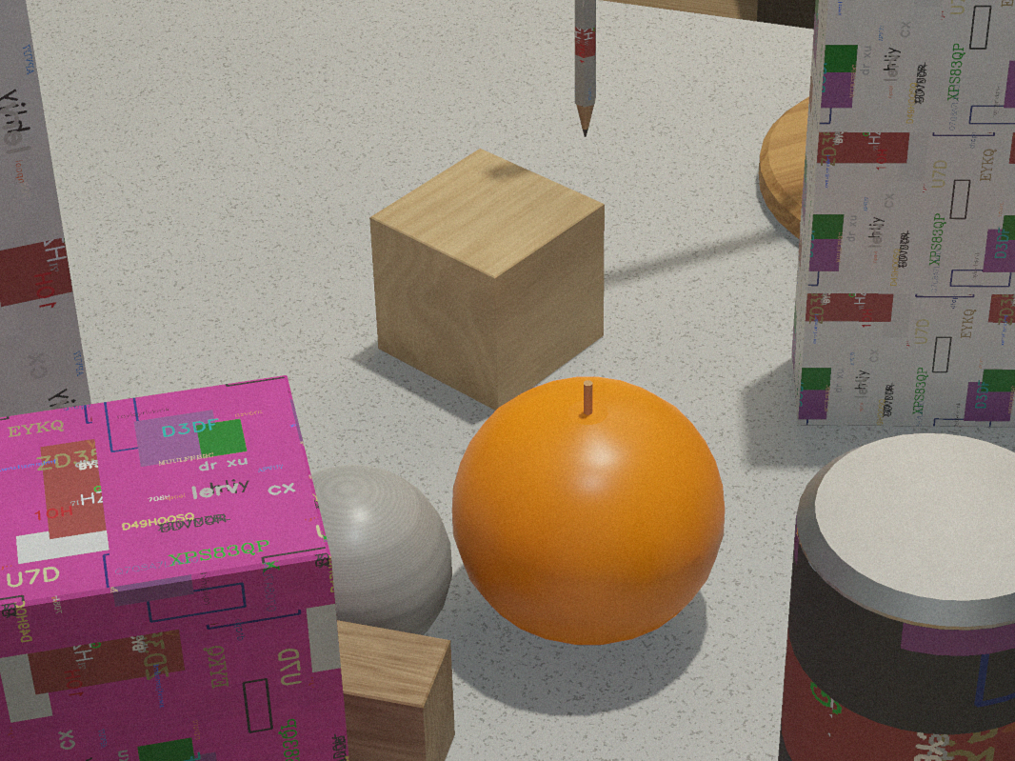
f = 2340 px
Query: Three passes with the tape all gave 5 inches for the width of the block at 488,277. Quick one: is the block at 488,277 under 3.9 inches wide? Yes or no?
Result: no
